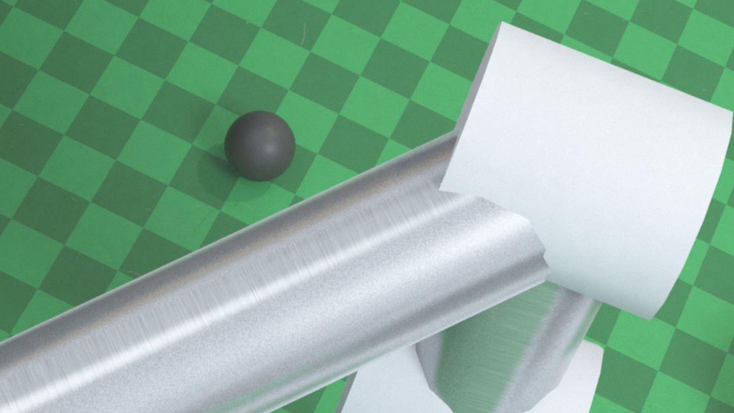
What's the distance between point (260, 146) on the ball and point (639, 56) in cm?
23.8 cm
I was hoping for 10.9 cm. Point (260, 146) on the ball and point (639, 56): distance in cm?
23.8 cm
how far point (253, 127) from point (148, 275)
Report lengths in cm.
34.9 cm
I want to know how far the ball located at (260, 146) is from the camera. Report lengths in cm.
122.4 cm
